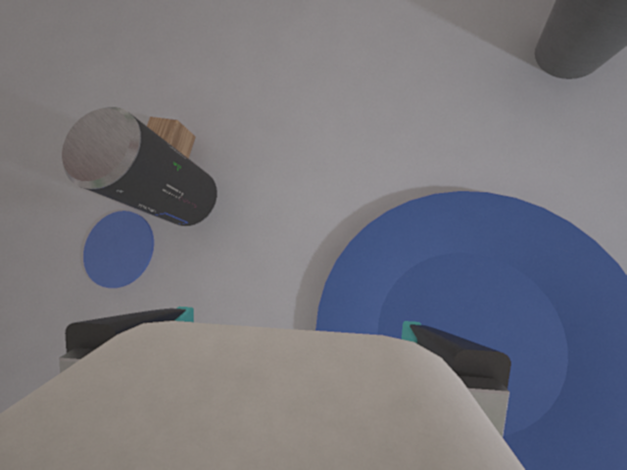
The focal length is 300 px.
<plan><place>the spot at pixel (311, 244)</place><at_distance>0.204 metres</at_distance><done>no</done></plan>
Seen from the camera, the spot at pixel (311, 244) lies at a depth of 0.3 metres.
